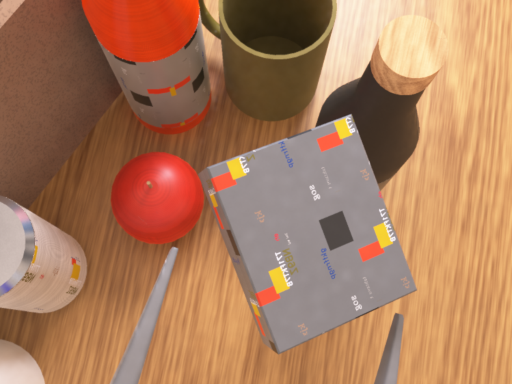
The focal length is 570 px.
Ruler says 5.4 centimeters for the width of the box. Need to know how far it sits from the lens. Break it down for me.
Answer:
Physical size ≈ 5.4 cm (given)
Endpoints: (233, 264), (386, 207)
Size in pixels = √((386 − 233)² + (264 − 207)²) = 163 px
Depth = focal length × physical size / size in pixels = 570 × 5.4 / 163 = 18.9 cm
